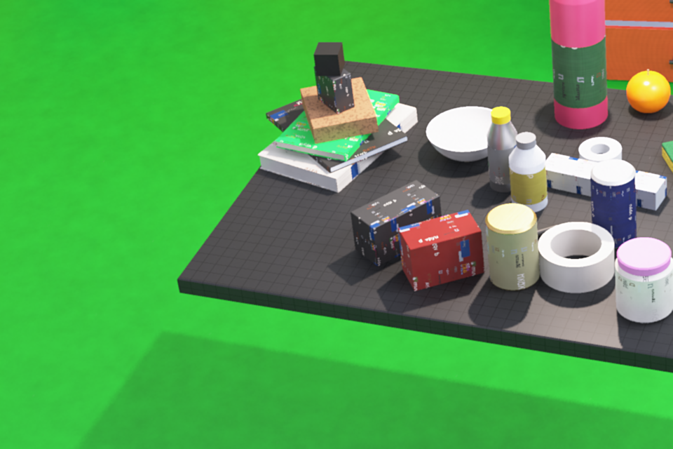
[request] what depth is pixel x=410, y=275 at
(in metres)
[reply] Roughly 2.63 meters
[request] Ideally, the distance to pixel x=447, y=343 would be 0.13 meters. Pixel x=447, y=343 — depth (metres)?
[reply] Roughly 3.78 meters
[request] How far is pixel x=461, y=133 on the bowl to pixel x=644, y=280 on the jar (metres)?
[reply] Roughly 0.58 meters
